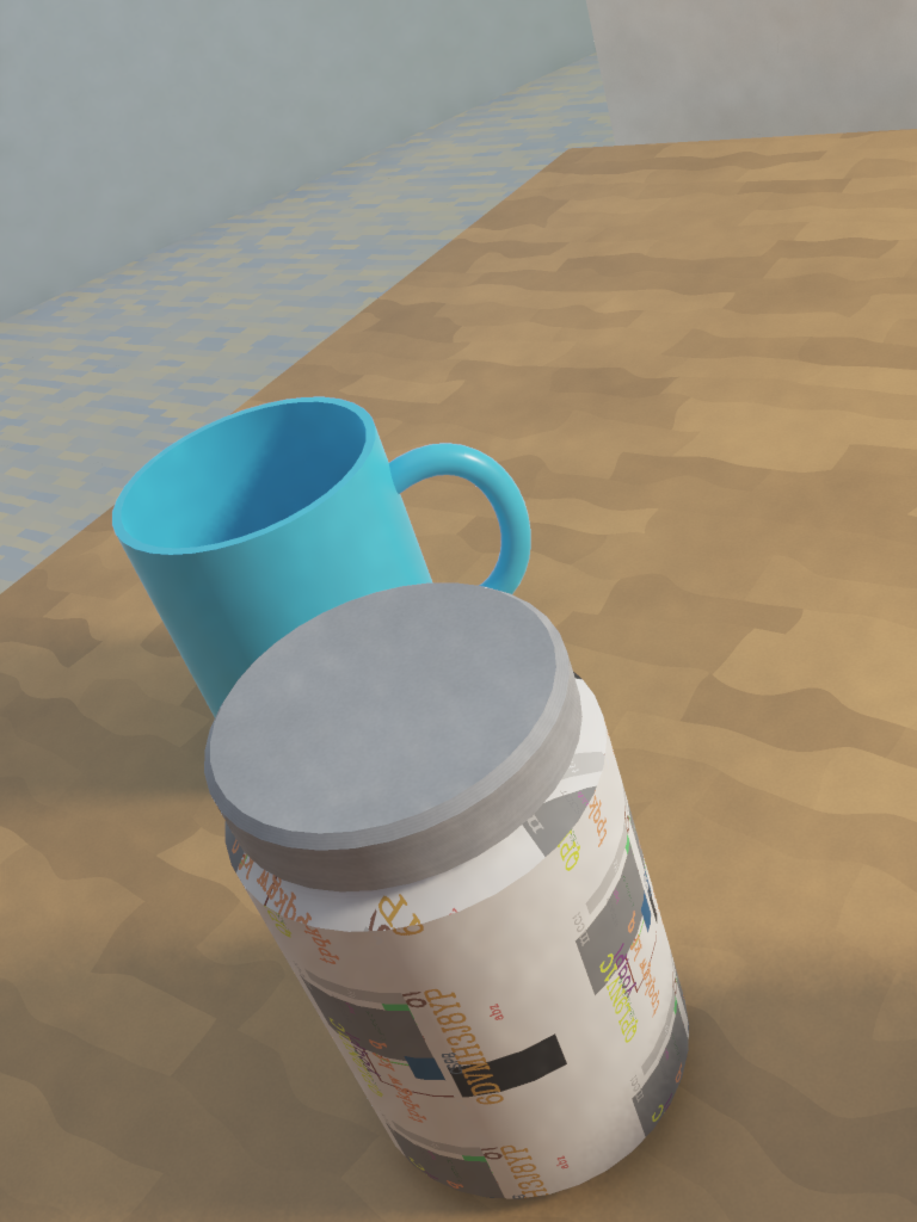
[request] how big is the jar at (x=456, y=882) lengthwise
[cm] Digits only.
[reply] 13
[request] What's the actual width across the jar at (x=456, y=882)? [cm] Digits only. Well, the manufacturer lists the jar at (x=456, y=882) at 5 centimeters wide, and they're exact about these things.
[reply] 5
